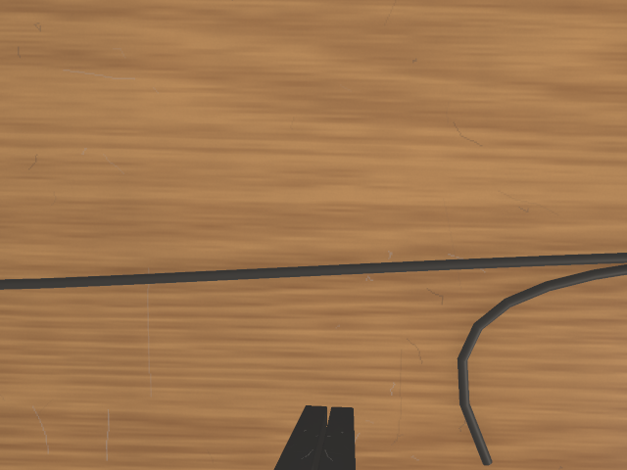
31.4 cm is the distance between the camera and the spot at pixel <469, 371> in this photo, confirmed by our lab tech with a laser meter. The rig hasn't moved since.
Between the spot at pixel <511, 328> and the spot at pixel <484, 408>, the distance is 5.6 cm.
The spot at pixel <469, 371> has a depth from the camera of 31.4 cm.
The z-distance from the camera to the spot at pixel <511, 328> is 30.9 cm.
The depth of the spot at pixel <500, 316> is 30.9 cm.
